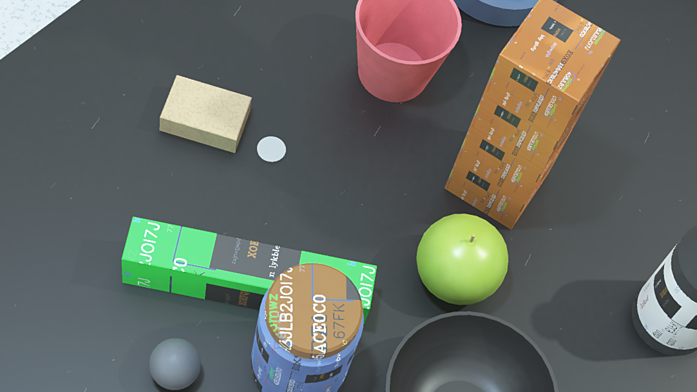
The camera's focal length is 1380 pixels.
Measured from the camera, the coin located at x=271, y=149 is 118 centimeters away.
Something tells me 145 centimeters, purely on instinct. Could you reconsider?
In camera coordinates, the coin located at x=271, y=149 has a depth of 118 centimeters.
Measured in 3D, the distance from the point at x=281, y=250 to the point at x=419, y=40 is 26 centimeters.
